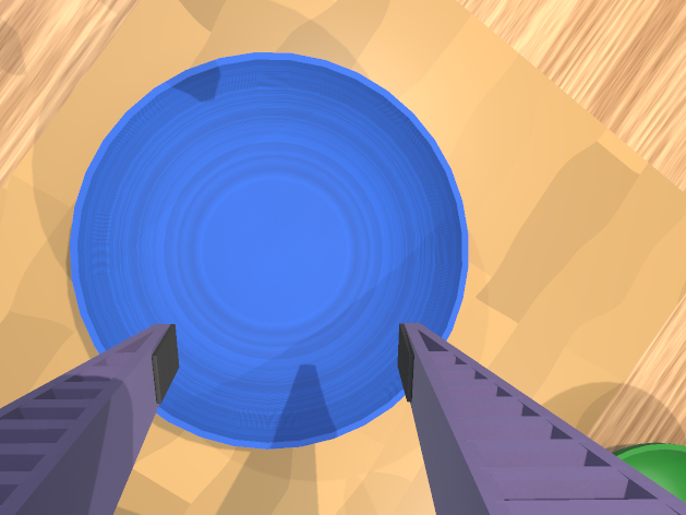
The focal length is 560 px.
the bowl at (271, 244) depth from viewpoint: 28 centimeters
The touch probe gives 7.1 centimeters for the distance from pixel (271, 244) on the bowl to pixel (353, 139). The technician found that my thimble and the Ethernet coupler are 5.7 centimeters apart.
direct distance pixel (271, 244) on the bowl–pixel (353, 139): 7.1 centimeters
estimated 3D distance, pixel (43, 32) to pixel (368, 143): 17.4 centimeters
